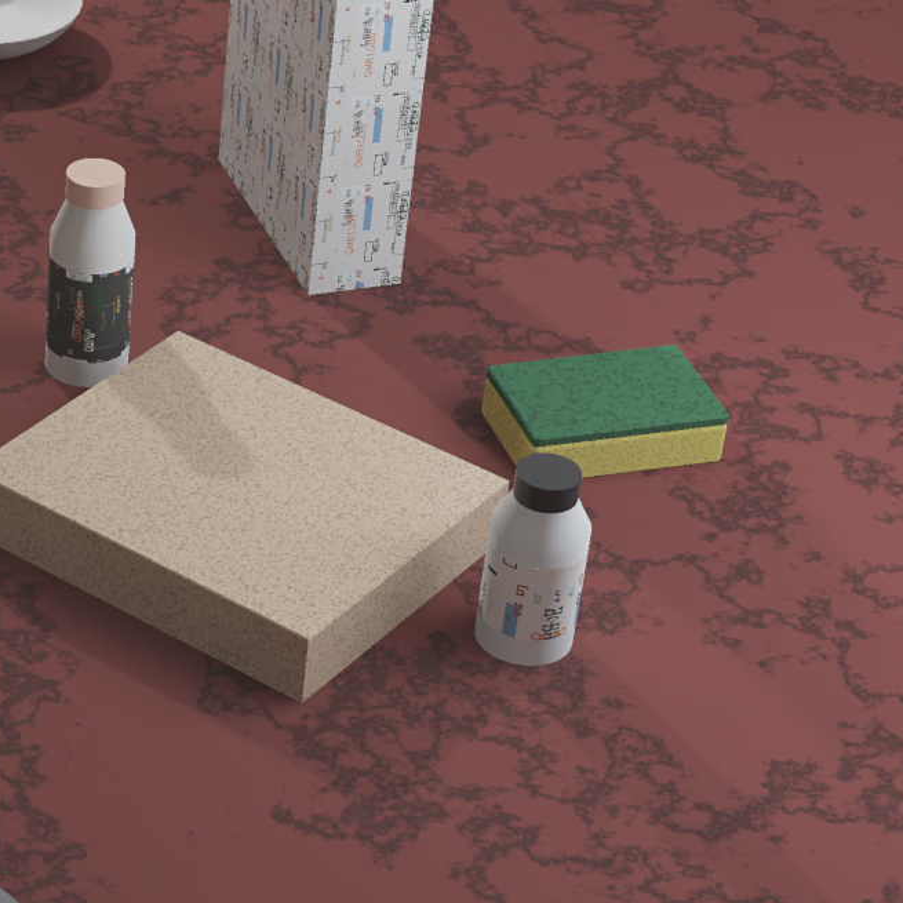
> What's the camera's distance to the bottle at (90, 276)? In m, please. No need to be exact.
Around 1.6 m.
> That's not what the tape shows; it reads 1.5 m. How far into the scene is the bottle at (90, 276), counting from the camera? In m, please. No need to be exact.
The depth is 1.5 m.
